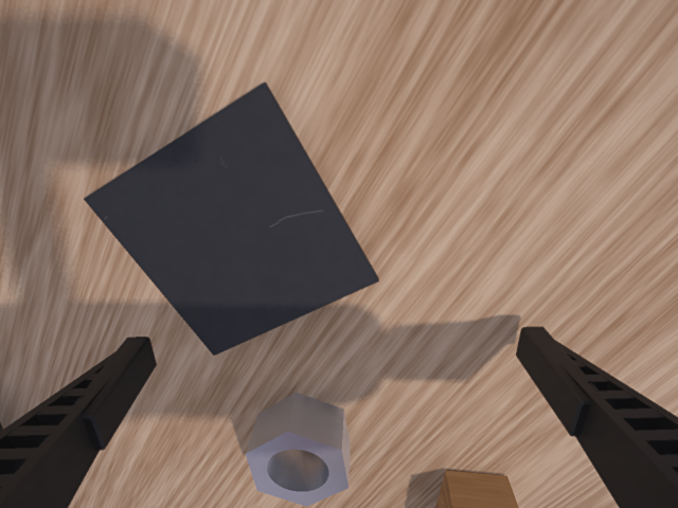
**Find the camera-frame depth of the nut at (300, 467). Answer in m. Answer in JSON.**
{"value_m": 0.142}

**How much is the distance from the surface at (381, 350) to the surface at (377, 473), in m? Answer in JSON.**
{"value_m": 0.06}

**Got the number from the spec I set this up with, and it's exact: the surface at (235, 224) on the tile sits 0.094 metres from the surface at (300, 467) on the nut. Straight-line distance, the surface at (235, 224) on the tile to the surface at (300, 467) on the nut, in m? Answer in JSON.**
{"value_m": 0.094}

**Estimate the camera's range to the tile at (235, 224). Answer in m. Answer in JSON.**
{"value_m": 0.11}

